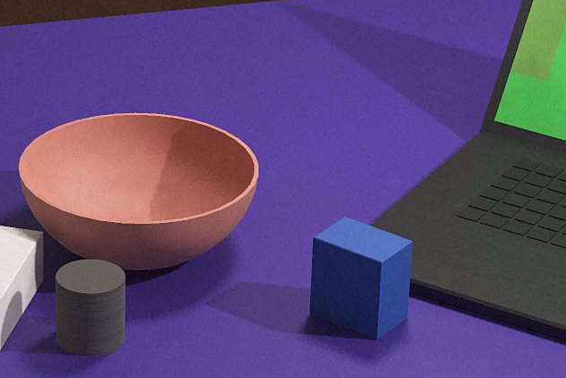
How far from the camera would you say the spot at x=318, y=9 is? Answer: 2.4 m.
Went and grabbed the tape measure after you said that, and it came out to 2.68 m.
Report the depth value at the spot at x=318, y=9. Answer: 2.68 m.
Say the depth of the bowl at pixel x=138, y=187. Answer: 2.31 m.
